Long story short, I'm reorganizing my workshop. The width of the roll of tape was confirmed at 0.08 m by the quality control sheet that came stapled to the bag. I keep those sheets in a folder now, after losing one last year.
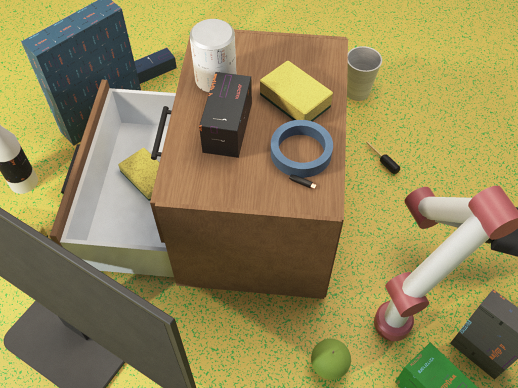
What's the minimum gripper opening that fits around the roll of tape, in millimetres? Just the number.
80
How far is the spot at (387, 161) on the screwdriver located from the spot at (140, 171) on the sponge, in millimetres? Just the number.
433
